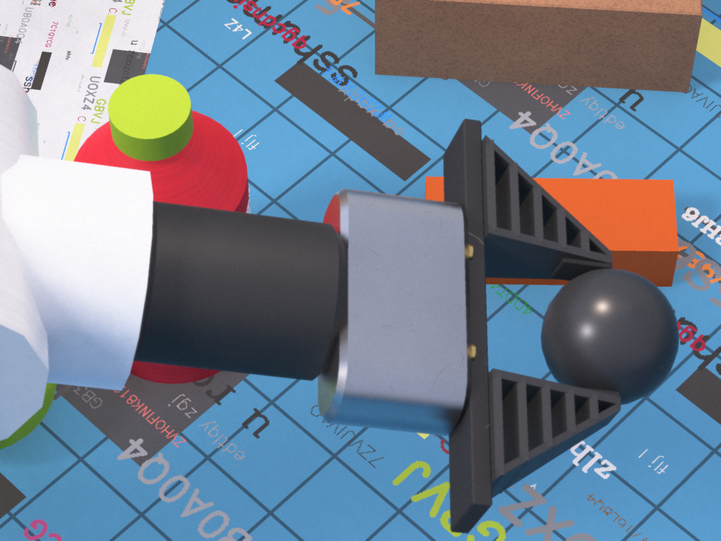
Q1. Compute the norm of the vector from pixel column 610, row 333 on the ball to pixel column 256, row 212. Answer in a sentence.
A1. As the crow flies, pixel column 610, row 333 on the ball to pixel column 256, row 212 is 30.2 centimetres.

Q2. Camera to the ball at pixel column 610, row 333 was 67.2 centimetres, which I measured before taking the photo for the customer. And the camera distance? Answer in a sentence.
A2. The depth of the ball at pixel column 610, row 333 is 67.2 centimetres.

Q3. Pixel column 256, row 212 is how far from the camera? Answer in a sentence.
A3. The range from the camera to pixel column 256, row 212 is 94.6 centimetres.

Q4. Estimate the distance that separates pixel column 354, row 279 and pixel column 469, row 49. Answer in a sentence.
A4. Pixel column 354, row 279 and pixel column 469, row 49 are 32.6 centimetres apart.

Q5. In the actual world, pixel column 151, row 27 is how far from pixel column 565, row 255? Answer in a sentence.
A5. The vector from pixel column 151, row 27 to pixel column 565, row 255 has a length of 36.4 centimetres.

